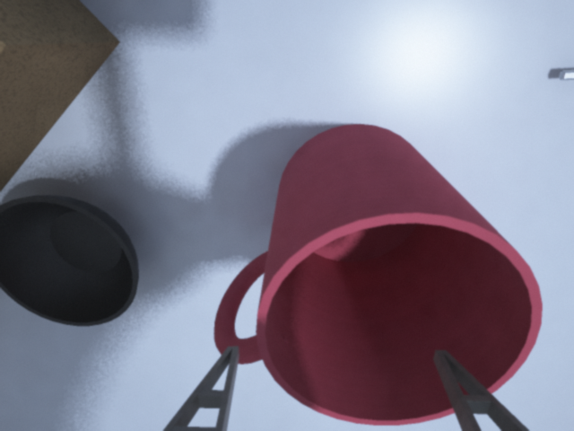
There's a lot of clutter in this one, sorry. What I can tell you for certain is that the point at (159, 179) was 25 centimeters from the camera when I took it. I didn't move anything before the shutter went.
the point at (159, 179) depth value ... 25 centimeters.
